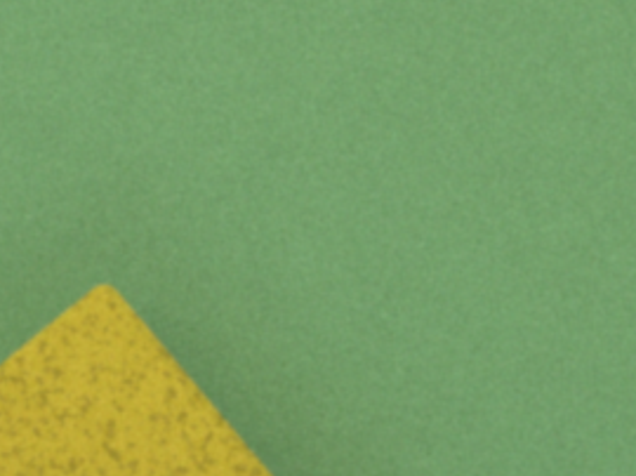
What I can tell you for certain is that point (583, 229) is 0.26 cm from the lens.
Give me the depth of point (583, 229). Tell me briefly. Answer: It looks closer to 0.264 m, so I'd double-check that 0.26 cm.
